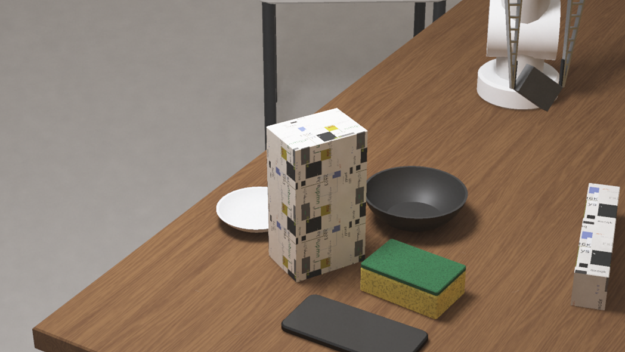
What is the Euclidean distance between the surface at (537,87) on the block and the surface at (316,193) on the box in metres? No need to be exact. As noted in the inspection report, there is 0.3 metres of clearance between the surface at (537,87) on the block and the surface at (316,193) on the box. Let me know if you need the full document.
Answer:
The stated value is 0.3 metres.
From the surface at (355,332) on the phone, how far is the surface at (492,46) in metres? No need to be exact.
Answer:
It comes to 0.7 metres.
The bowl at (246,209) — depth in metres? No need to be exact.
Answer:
1.8 metres from the camera.
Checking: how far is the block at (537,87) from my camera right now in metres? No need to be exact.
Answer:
1.5 metres from the camera.
